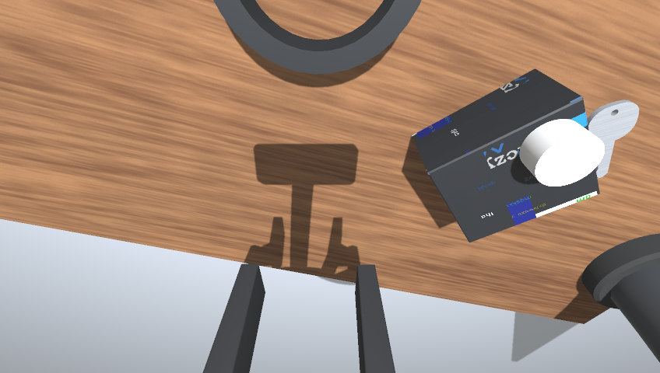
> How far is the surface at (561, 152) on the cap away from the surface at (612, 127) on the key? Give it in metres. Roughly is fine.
0.09 m
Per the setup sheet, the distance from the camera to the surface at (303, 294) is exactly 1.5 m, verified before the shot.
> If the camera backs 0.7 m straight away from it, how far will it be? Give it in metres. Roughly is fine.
2.2 m
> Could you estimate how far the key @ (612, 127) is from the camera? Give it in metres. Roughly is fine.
0.19 m
